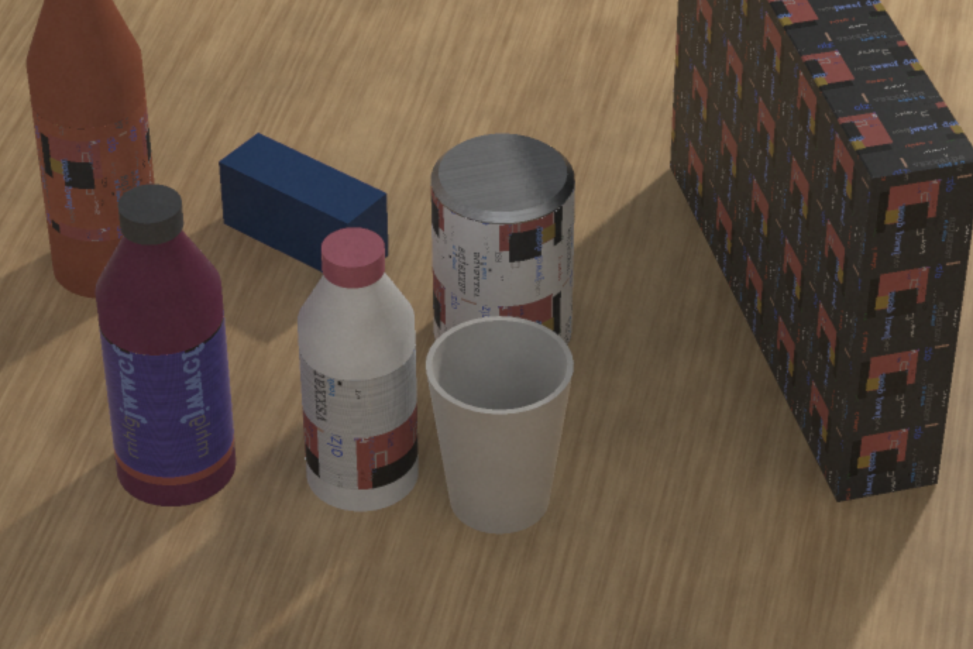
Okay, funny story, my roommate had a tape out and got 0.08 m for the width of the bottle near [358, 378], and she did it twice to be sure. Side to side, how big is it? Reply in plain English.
0.08 m, as you mentioned.
